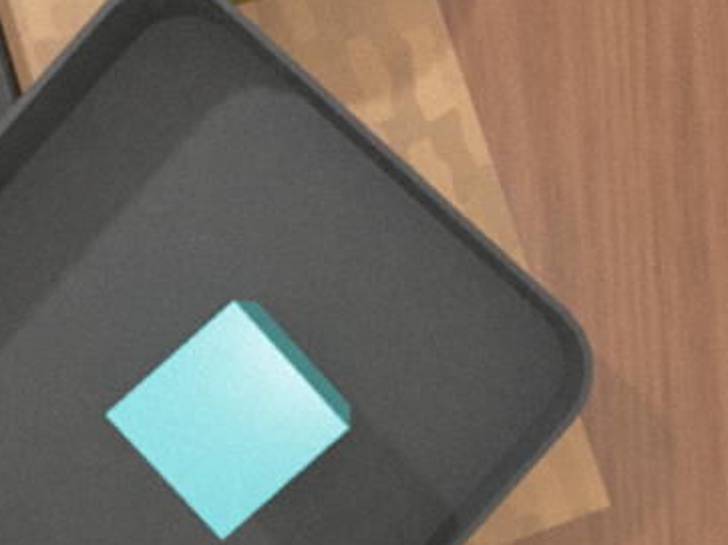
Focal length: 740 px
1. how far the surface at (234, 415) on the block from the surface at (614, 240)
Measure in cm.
13.4 centimeters
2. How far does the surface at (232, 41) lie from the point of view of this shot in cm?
23.7 centimeters
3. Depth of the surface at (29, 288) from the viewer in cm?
23.3 centimeters
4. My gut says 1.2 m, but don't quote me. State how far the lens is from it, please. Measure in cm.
23.3 centimeters
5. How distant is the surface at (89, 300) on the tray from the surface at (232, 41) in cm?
9.2 centimeters
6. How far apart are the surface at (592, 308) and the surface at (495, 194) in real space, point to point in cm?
4.9 centimeters
